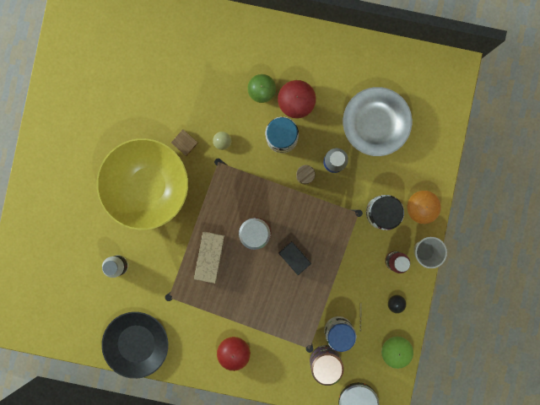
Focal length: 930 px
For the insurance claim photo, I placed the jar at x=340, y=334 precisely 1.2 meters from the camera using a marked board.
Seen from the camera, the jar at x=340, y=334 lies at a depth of 1.2 meters.
